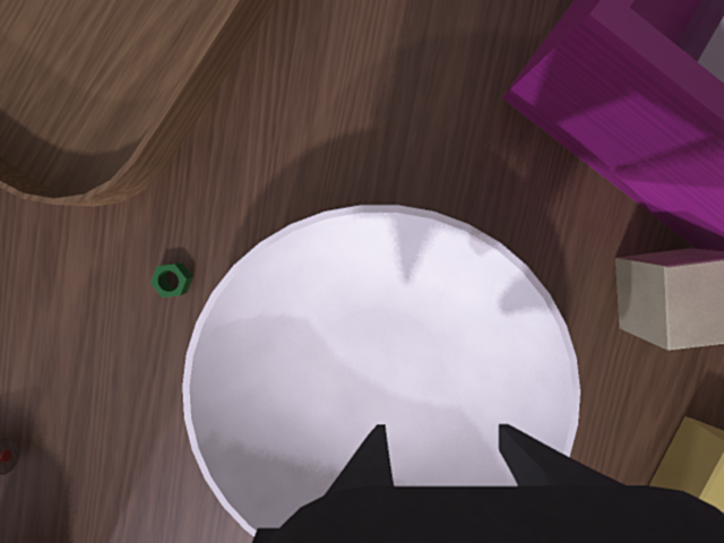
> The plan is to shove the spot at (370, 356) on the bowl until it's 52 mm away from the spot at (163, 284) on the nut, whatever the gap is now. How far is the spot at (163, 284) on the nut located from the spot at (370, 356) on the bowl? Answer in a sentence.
The straight-line distance between the spot at (163, 284) on the nut and the spot at (370, 356) on the bowl is 112 mm.
